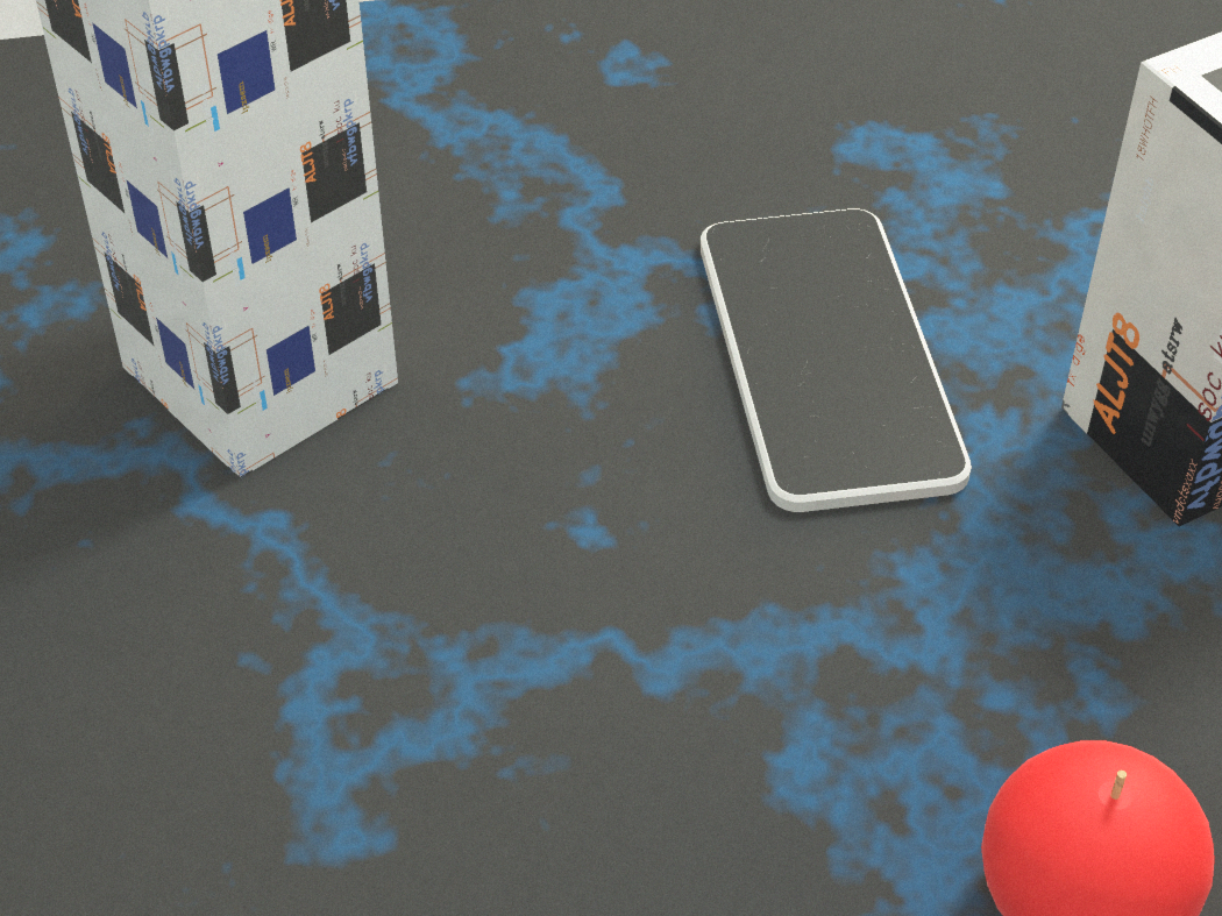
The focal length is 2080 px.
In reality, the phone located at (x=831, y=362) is 7 cm wide.
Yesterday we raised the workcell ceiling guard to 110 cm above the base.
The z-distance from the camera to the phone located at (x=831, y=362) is 75 cm.
